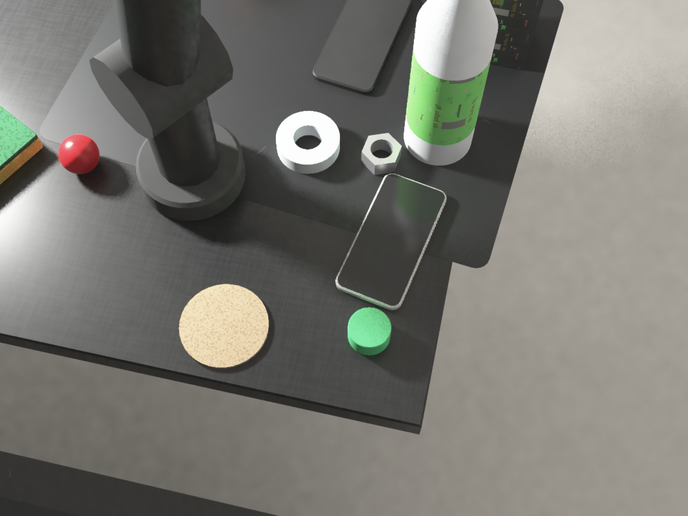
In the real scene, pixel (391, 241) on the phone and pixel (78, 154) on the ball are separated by 34.4 centimetres, point to point.
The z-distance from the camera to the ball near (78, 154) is 92 centimetres.
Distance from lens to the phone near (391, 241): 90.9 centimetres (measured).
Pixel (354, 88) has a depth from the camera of 99.7 centimetres.
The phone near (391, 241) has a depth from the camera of 90.9 centimetres.
